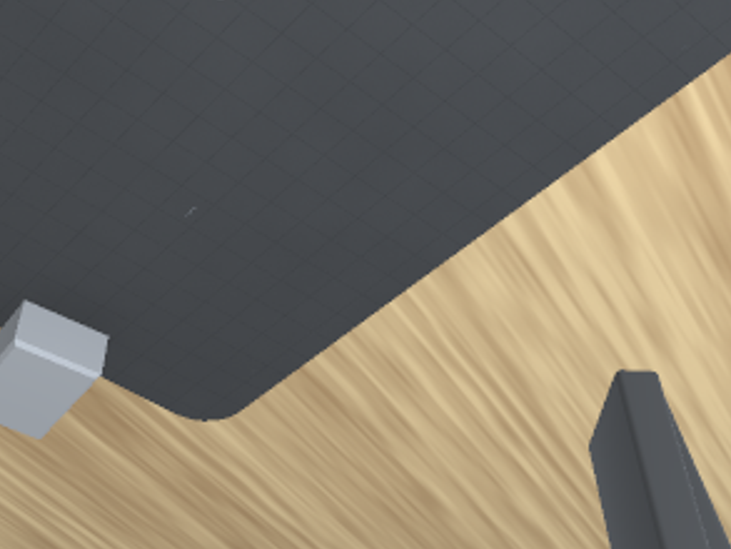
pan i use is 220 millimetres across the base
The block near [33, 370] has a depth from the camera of 315 millimetres.
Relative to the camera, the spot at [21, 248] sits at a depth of 302 millimetres.
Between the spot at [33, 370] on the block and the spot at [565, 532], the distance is 220 millimetres.
